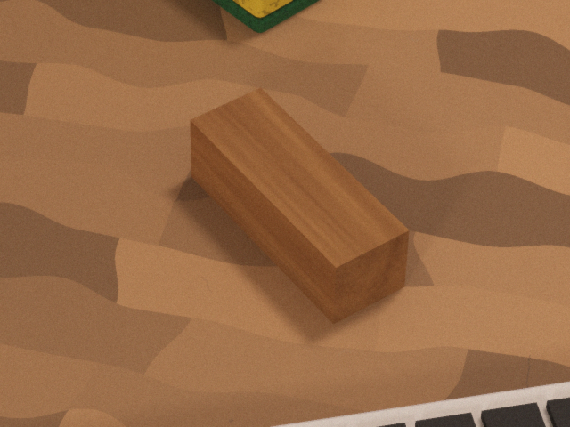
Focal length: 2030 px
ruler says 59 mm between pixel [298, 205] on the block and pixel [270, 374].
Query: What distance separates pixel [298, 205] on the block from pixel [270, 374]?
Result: 59 mm
